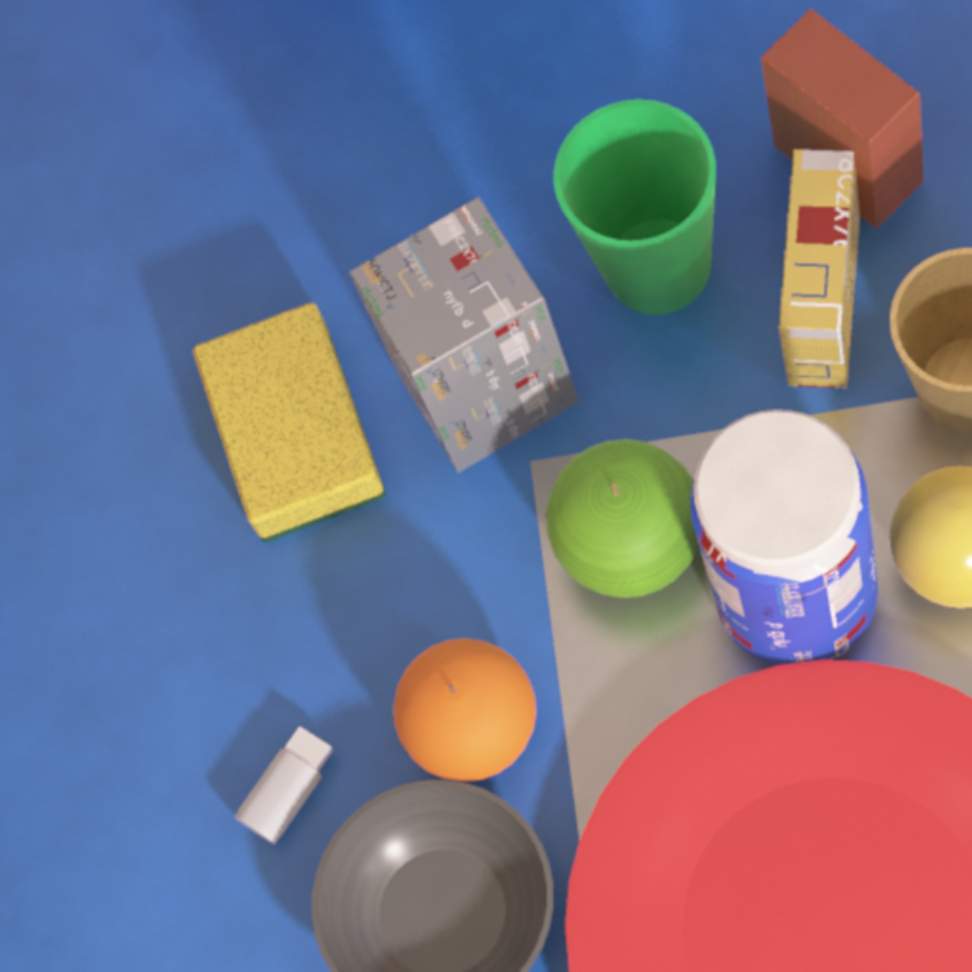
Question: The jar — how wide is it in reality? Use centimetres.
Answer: Approximately 8 centimetres.

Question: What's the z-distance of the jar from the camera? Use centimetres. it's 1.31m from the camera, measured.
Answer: 131 centimetres.

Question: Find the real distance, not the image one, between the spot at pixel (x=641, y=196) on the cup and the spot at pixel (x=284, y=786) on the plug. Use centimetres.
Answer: Approximately 35 centimetres.

